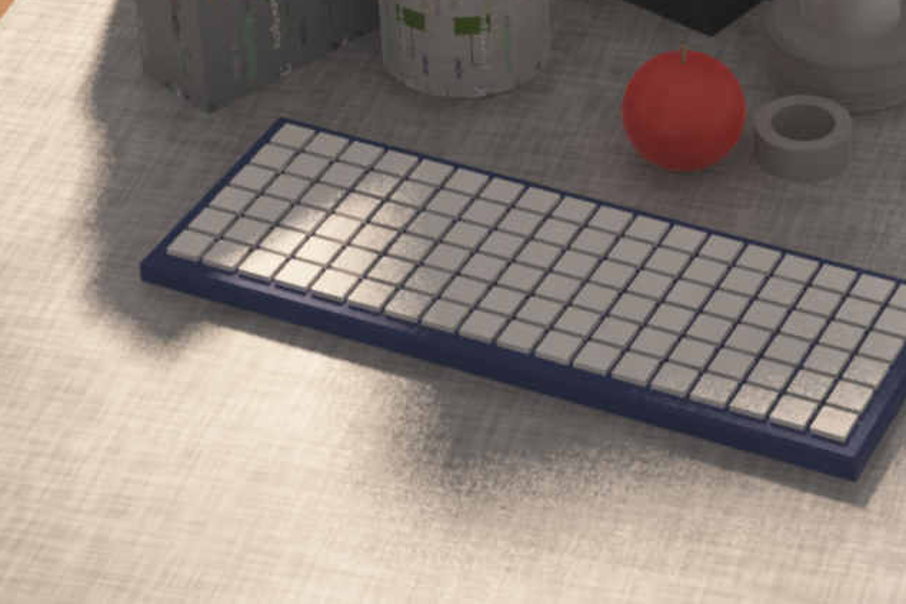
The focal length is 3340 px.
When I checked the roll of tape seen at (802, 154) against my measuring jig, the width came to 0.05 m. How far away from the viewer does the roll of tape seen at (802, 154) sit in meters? 1.74
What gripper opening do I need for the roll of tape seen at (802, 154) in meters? 0.05
